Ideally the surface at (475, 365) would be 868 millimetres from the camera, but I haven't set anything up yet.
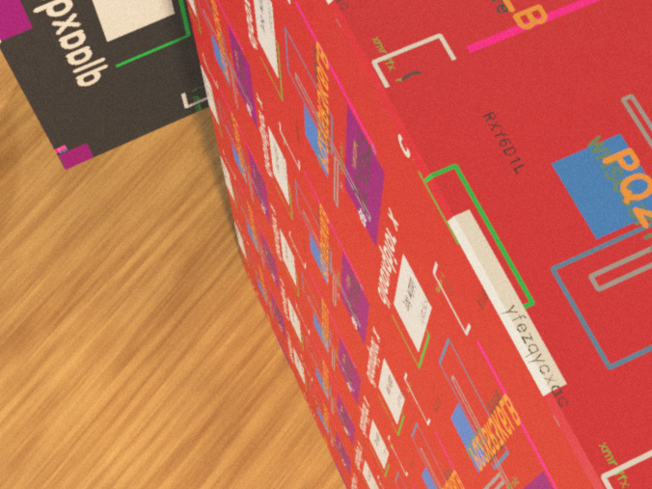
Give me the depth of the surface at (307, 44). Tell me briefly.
That's 156 millimetres.
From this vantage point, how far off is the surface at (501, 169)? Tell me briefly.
It's roughly 125 millimetres from the lens.
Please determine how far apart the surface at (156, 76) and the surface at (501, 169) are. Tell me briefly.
They're about 331 millimetres apart.
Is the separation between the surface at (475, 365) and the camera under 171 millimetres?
yes
